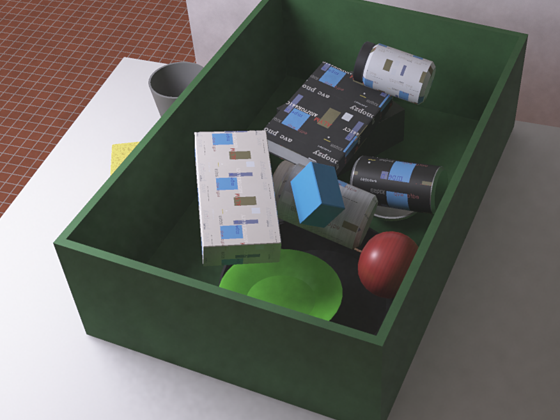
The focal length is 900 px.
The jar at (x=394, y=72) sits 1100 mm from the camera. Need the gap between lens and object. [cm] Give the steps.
Distance from the camera ≈ 110.0 cm (as stated)
There's nothing to calculate: the depth is 110.0 cm.
